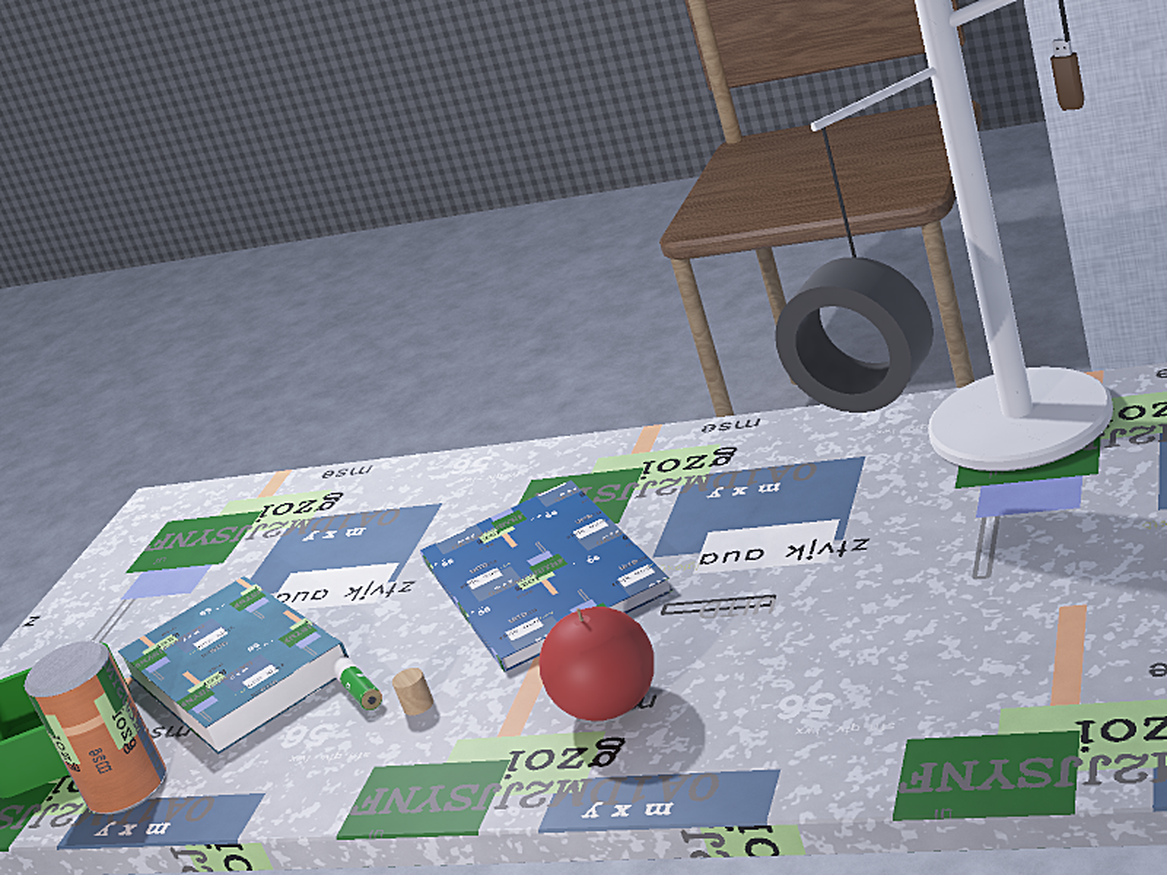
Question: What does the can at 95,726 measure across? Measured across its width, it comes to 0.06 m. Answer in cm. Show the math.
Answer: Actual span = 6.0 cm, as given
Answer: 6.0 cm
